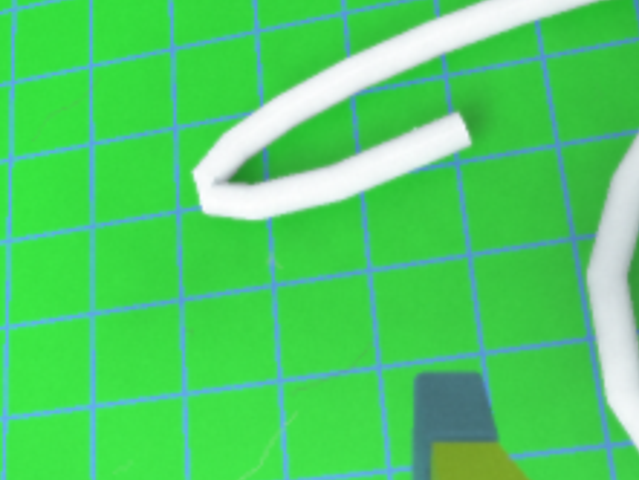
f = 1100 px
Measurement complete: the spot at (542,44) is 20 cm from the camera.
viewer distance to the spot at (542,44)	20 cm
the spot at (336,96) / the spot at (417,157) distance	2 cm
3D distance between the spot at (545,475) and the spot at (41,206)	10.8 cm
